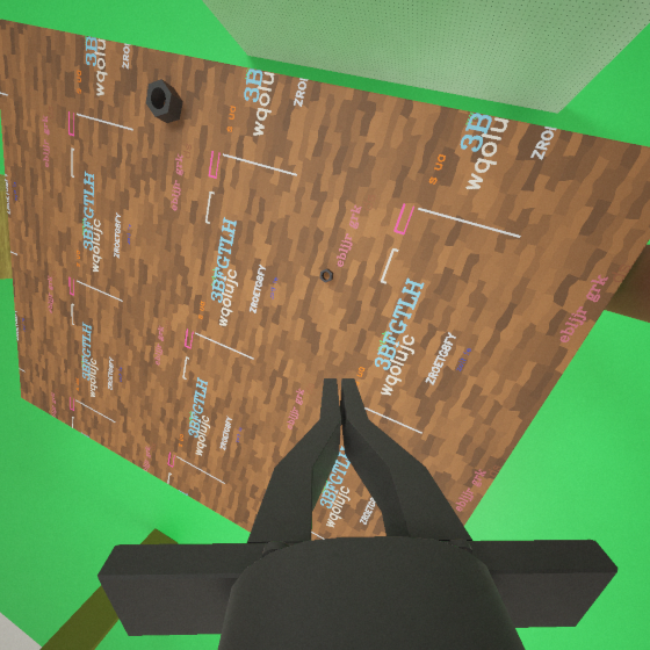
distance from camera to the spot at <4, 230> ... 99 centimetres
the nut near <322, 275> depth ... 37 centimetres
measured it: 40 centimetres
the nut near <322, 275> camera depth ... 40 centimetres
